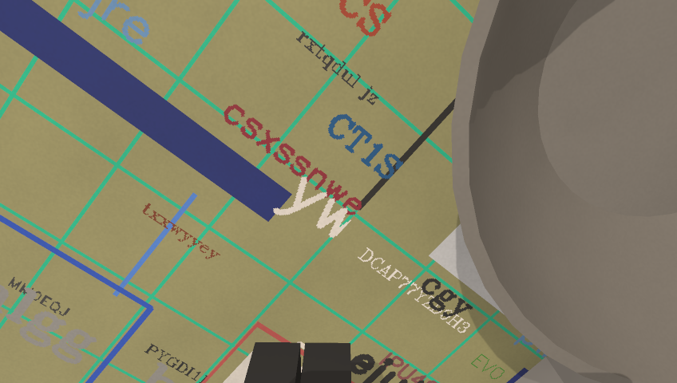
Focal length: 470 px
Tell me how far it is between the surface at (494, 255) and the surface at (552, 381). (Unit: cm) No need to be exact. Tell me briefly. Between the surface at (494, 255) and the surface at (552, 381), the distance is 7 cm.
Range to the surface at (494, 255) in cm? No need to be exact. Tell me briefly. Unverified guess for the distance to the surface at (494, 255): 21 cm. Relative to the camera, the surface at (494, 255) sits at a depth of 9 cm.
